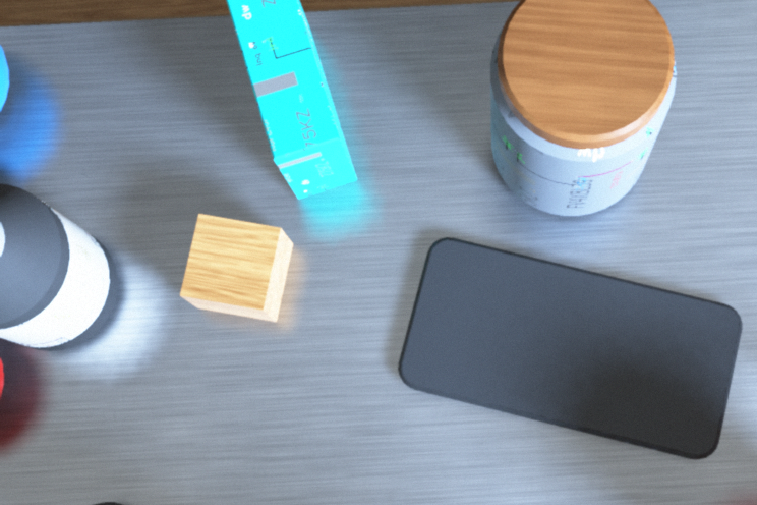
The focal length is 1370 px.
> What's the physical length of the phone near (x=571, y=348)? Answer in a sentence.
That's around 14.6 cm.
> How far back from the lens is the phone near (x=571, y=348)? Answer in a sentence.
I'd say 61.5 cm.
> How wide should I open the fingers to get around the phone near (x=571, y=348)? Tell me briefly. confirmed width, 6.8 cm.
6.8 cm wide.
